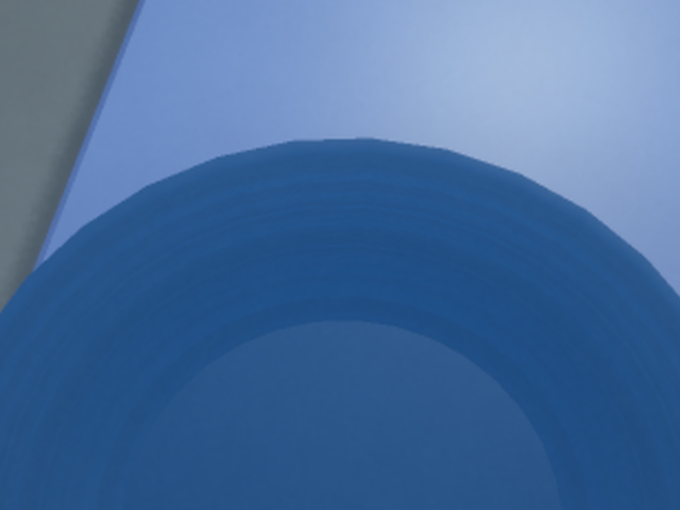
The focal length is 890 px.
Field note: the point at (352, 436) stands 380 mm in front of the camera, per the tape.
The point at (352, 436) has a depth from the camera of 380 mm.
